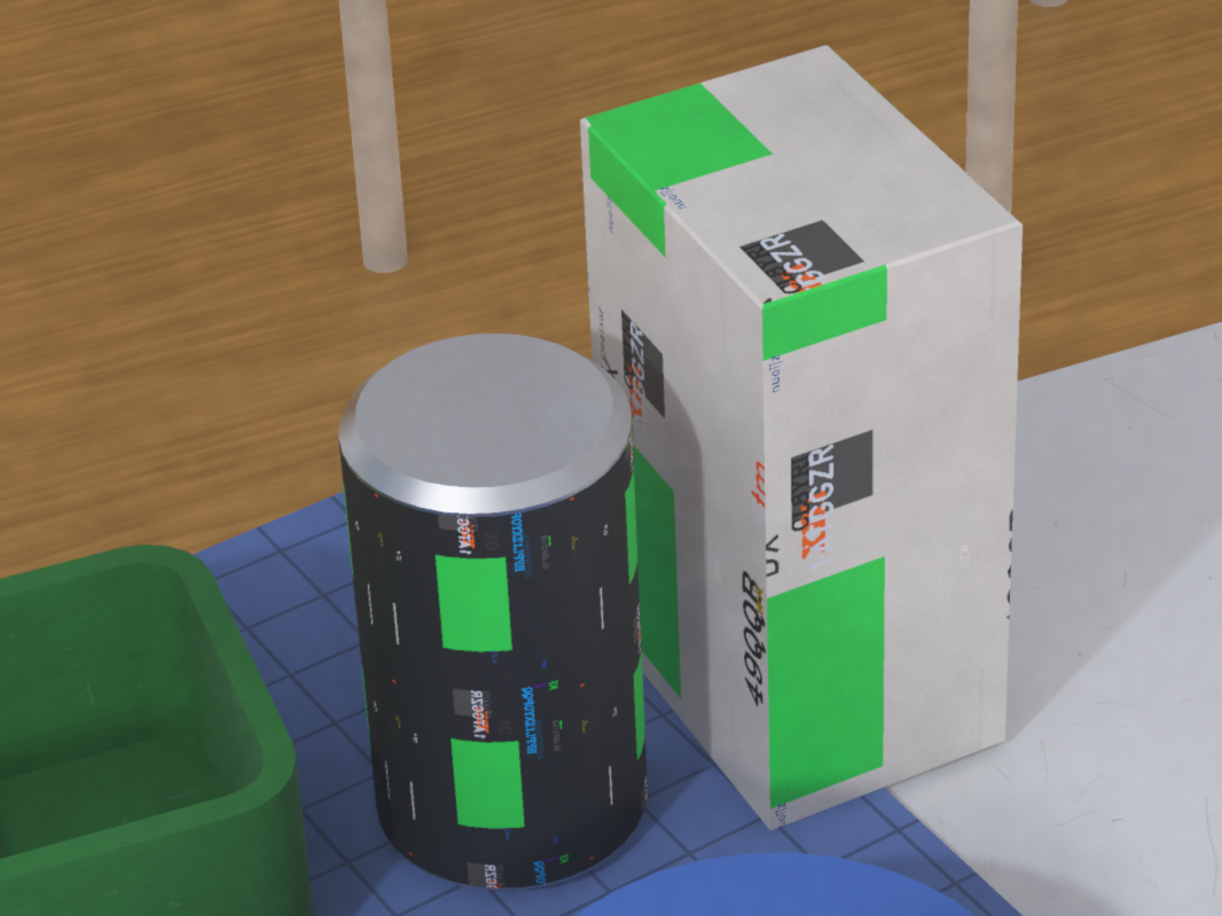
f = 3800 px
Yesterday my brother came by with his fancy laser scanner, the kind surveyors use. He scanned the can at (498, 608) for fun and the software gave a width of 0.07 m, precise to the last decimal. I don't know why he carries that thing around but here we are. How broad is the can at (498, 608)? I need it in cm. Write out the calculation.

Actual span = 7.0 cm (your figure)
Answer: 7.0 cm
